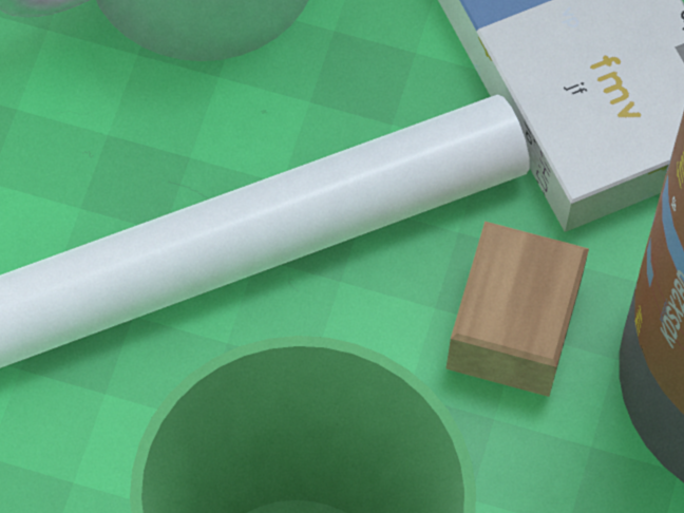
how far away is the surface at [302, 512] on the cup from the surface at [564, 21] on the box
roughly 171 millimetres
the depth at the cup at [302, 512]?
roughly 884 millimetres
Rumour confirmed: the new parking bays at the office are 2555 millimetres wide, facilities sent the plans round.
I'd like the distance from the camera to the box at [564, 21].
roughly 937 millimetres
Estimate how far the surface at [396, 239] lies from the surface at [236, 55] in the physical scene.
roughly 78 millimetres
